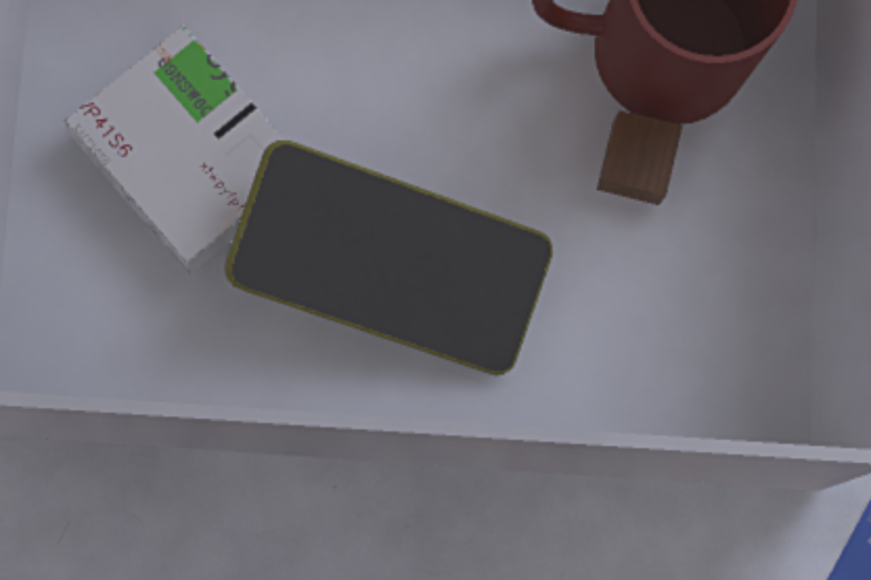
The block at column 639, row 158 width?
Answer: 33mm
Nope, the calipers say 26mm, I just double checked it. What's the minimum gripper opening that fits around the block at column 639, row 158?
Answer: 26mm
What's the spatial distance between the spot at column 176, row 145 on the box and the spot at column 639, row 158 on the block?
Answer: 175mm
